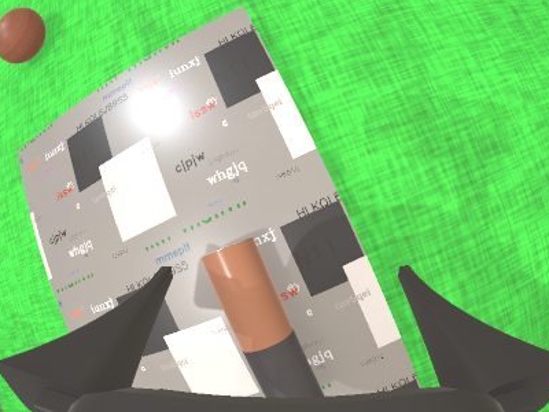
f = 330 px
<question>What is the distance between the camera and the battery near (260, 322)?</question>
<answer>~108 millimeters</answer>
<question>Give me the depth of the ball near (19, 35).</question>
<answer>~143 millimeters</answer>
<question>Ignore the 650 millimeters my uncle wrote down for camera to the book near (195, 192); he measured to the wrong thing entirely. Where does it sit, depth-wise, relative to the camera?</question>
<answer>~134 millimeters</answer>
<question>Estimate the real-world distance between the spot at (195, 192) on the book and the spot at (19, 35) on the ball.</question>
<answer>~163 millimeters</answer>
